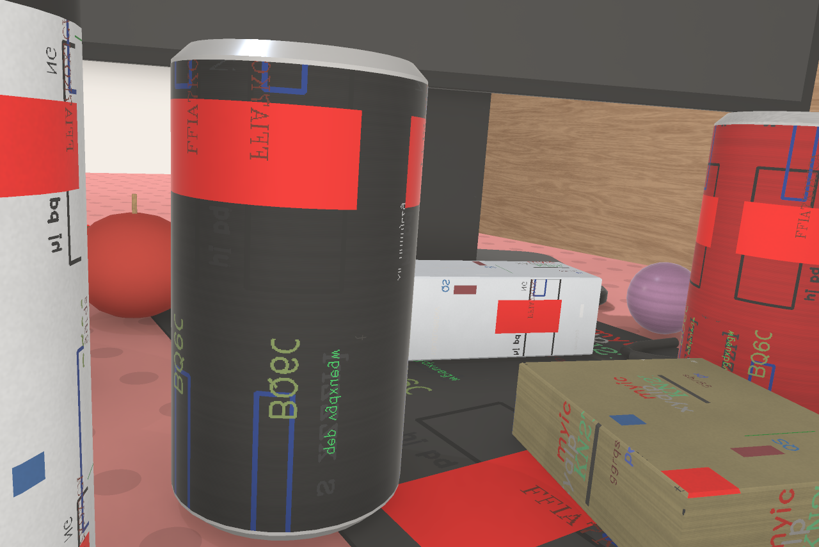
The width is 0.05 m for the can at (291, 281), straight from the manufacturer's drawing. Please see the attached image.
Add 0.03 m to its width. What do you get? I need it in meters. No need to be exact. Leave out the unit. 0.08
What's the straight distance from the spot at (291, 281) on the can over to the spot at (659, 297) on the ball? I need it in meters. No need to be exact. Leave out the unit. 0.23
